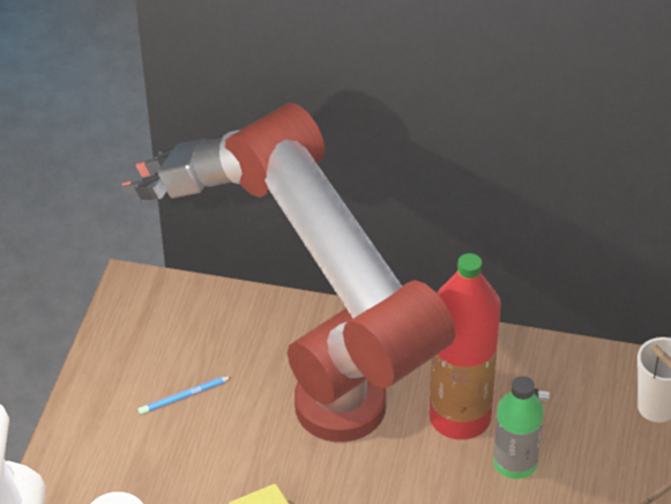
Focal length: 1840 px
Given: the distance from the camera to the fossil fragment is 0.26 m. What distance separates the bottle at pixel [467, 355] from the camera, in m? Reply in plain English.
Somewhere near 2.43 m.
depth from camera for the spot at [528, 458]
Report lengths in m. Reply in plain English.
The spot at [528, 458] sits about 2.48 m away.
